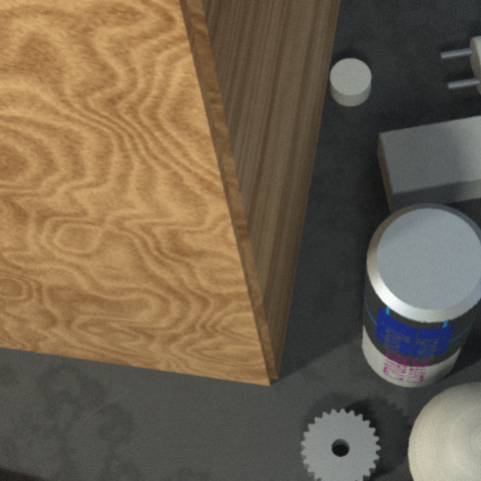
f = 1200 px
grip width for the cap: 2.2 cm
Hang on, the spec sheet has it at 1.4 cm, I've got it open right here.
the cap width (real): 1.4 cm
